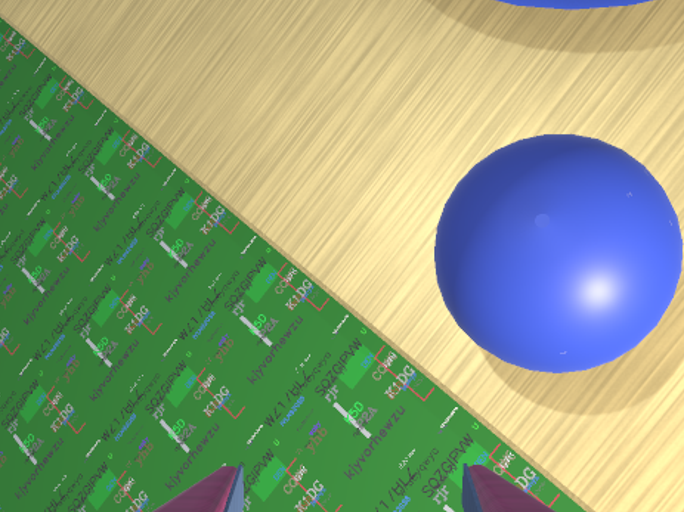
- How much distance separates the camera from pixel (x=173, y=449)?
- 1.043 meters
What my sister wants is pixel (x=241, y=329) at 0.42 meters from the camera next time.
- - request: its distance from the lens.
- 1.049 meters
